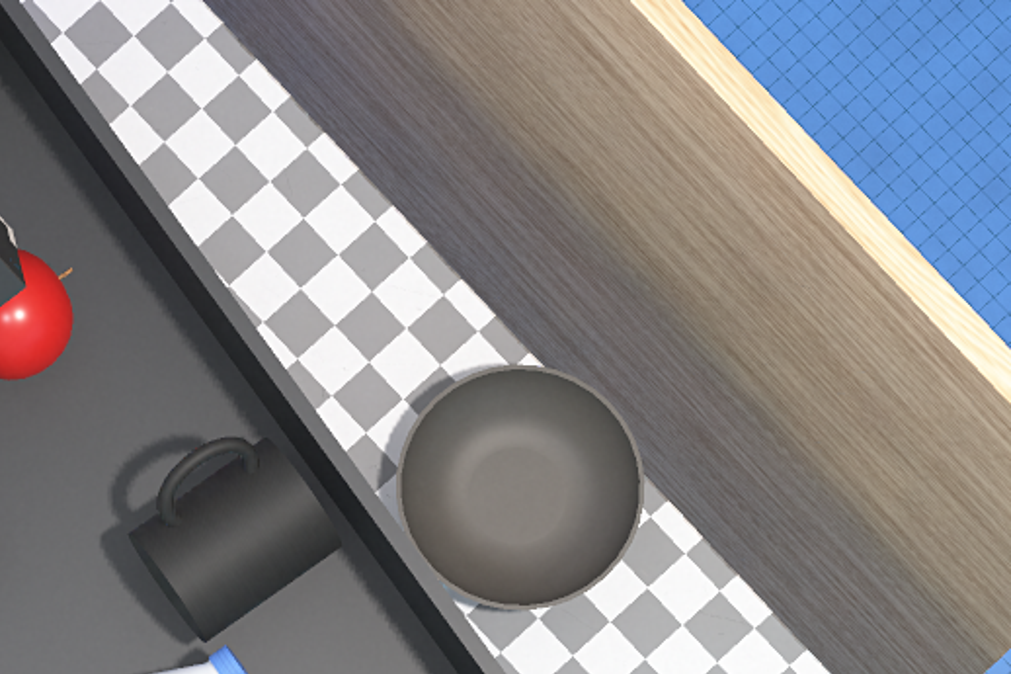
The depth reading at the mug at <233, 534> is 368 cm.
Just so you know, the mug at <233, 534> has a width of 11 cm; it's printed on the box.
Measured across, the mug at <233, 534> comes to 11 cm.
